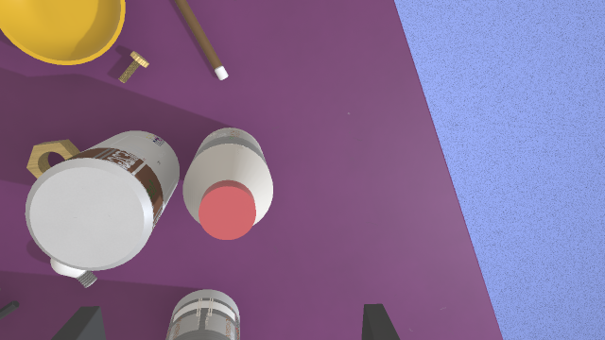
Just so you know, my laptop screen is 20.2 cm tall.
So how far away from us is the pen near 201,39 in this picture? 31.2 cm
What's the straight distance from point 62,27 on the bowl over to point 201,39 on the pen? 10.2 cm
